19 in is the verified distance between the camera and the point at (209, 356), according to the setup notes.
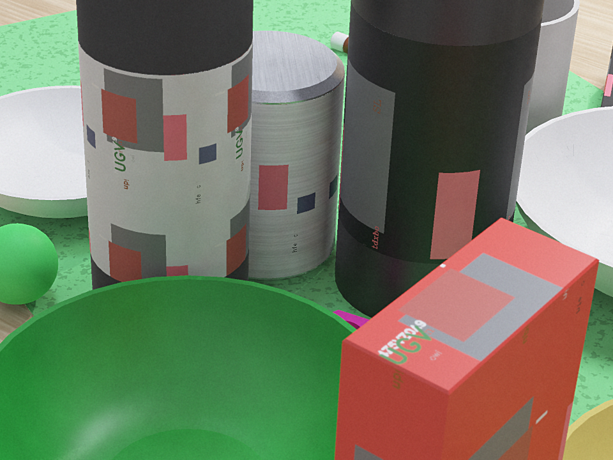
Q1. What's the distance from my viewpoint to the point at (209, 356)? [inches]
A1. 19

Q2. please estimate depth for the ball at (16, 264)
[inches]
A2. 20

